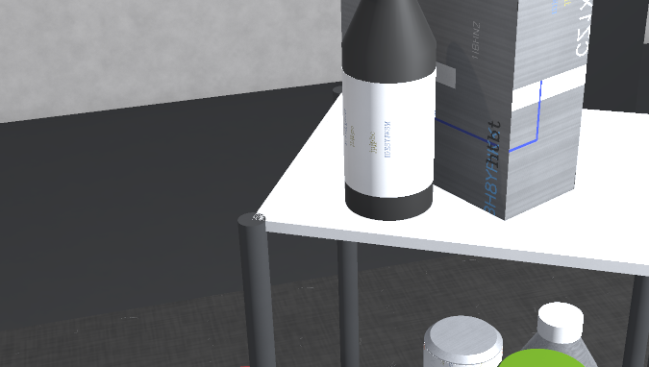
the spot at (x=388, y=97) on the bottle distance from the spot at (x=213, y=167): 93.9 inches
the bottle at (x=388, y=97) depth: 20.3 inches
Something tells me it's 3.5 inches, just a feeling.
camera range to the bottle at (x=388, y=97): 20.3 inches
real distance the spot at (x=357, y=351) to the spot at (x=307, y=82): 104.1 inches
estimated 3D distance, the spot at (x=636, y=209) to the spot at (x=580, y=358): 5.8 inches
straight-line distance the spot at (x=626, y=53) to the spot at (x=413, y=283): 86.2 inches
